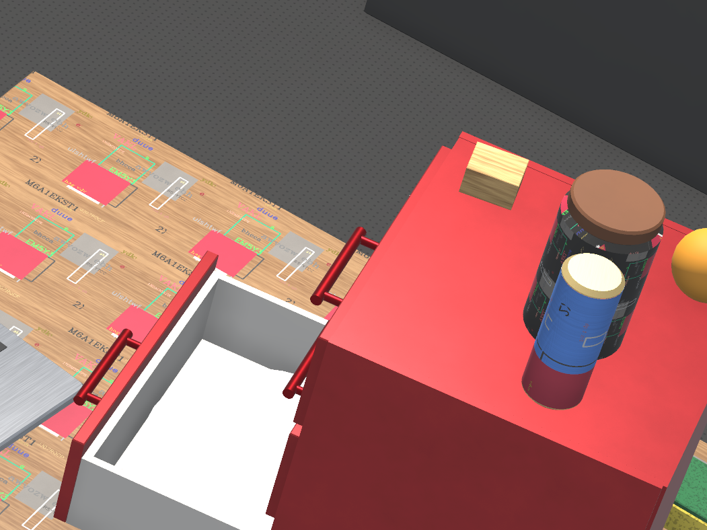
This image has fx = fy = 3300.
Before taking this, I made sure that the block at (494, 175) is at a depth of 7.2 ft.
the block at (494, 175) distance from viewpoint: 7.2 ft
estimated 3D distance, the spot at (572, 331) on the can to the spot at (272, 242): 1.8 ft
